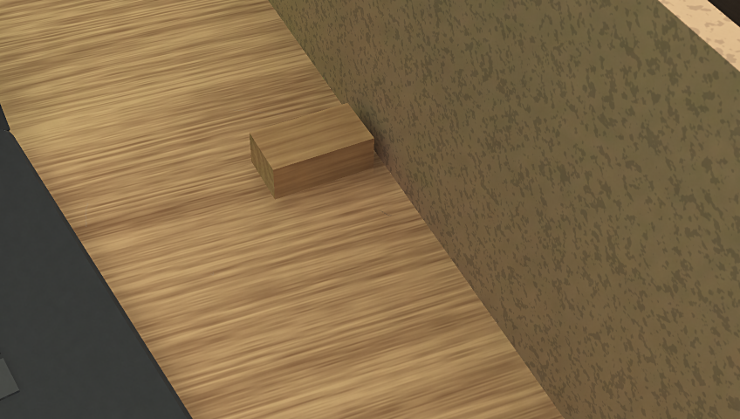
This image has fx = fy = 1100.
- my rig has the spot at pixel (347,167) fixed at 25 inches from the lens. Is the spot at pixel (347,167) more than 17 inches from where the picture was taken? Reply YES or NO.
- YES
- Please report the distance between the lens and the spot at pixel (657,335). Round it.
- It's 17 inches away.
